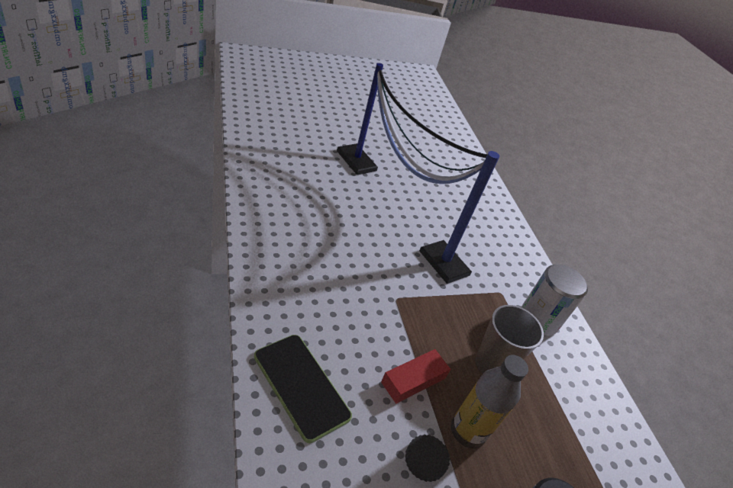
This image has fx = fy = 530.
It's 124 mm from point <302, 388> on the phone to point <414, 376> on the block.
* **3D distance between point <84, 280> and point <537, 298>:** 1278 mm
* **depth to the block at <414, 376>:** 588 mm
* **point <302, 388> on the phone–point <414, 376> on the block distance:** 124 mm
